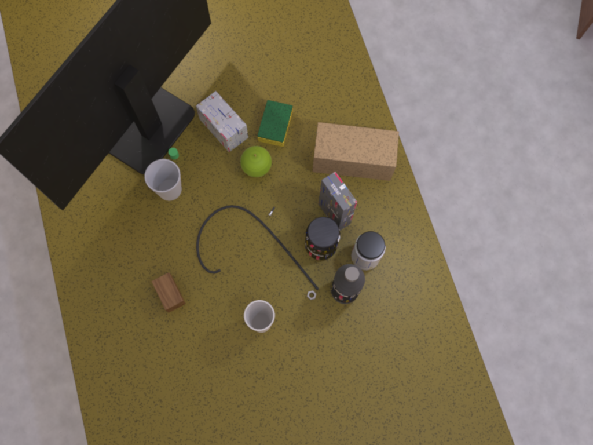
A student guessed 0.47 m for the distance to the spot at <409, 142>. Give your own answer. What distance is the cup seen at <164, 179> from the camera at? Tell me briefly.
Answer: Roughly 1.64 m.
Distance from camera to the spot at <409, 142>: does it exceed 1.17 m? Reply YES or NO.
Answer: YES
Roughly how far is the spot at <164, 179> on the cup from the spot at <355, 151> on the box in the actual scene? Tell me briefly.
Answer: 0.48 m or so.
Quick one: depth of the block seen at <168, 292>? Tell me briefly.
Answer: I'd say 1.52 m.
